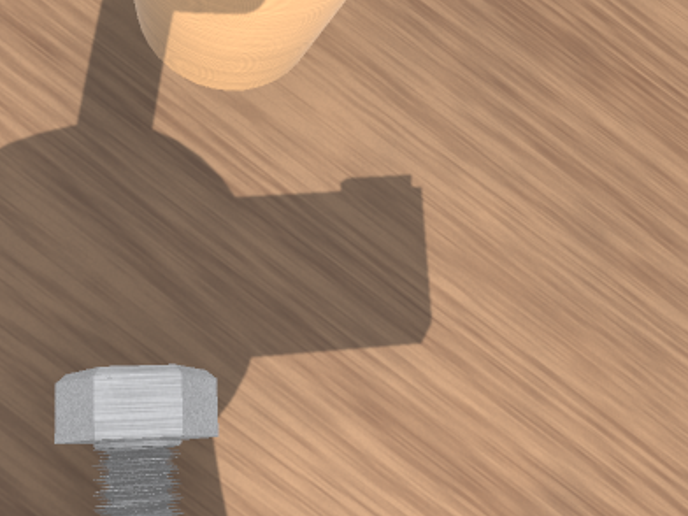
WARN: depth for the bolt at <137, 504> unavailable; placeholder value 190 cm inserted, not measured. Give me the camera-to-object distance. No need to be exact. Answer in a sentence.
The depth is 18 cm.
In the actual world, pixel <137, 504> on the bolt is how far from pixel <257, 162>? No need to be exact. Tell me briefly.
9 cm
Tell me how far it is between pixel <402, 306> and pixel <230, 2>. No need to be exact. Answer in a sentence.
It's about 9 cm.
